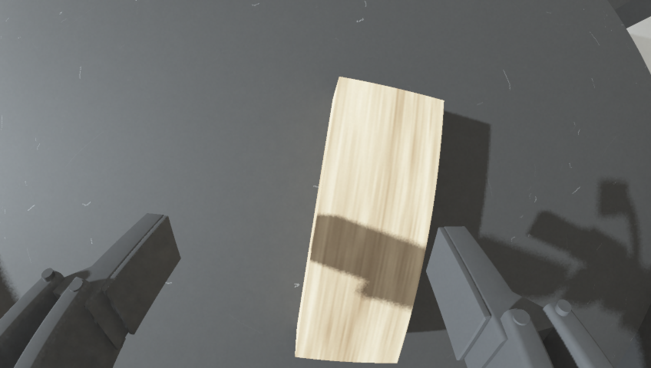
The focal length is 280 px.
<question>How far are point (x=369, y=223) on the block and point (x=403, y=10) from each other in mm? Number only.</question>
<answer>158</answer>
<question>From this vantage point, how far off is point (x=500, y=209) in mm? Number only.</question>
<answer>175</answer>
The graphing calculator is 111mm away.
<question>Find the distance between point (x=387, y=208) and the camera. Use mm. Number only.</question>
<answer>133</answer>
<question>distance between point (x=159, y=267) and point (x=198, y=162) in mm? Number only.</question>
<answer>96</answer>
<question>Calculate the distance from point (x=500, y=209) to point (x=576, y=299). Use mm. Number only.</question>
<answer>155</answer>
